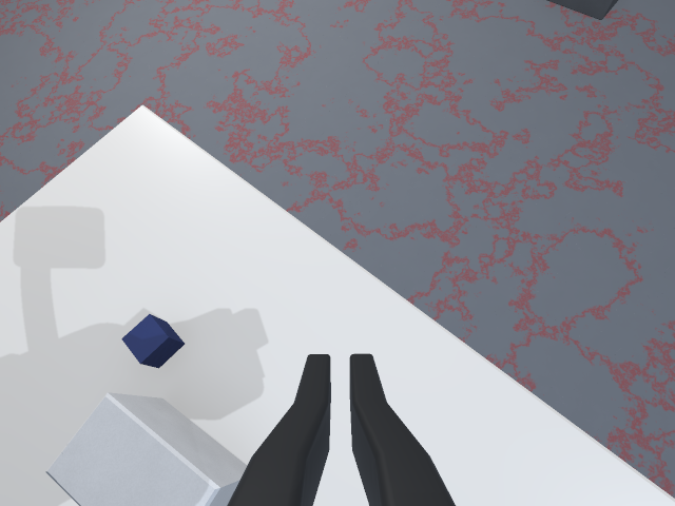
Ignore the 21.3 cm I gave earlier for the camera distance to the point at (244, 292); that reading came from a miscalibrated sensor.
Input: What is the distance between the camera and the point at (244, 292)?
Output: About 25.2 cm.
